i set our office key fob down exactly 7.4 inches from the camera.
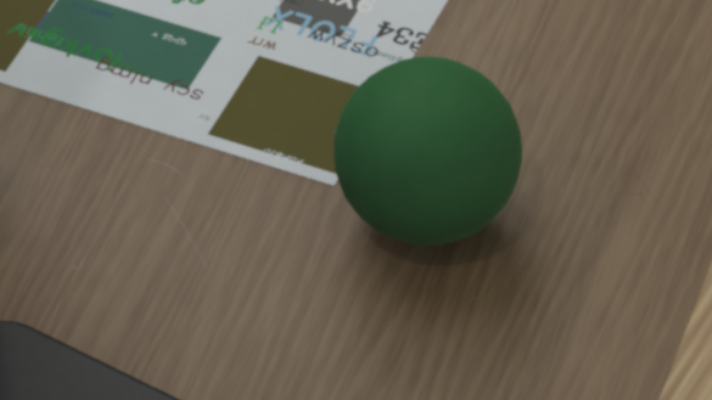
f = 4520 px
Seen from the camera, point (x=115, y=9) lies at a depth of 42.8 inches.
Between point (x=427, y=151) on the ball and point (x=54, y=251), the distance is 3.7 inches.
